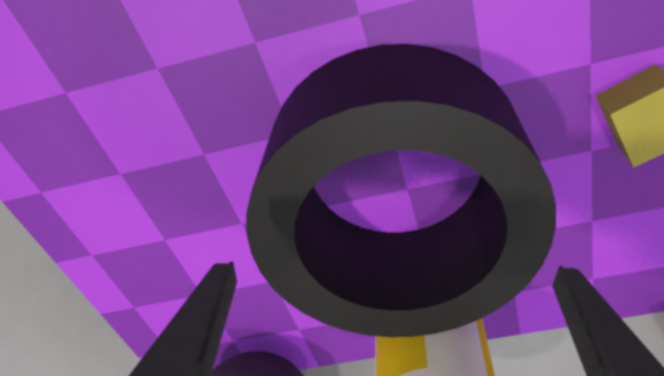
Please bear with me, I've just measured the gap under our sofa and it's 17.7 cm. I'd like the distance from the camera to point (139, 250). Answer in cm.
25.7
